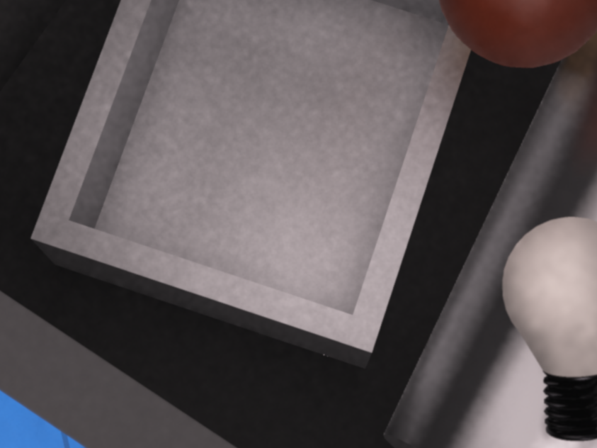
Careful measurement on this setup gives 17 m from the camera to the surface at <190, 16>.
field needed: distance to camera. It looks closer to 16.9 inches, so I'd double-check that 17 m.
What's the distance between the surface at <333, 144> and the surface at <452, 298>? 2.9 inches
